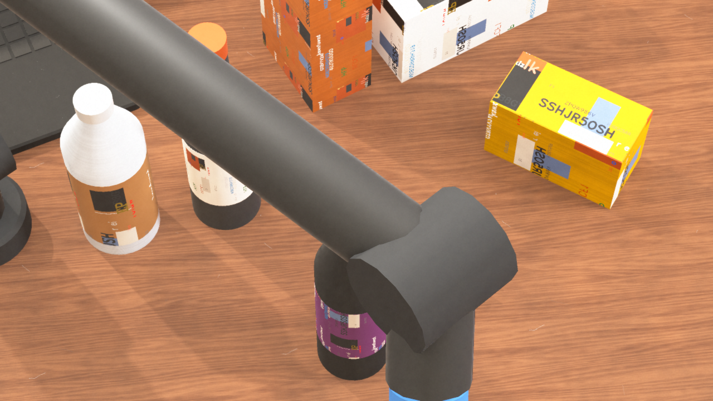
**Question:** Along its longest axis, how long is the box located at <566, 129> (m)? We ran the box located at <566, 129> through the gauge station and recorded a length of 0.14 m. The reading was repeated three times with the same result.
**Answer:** 0.14 m

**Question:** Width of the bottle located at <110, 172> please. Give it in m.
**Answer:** 0.07 m

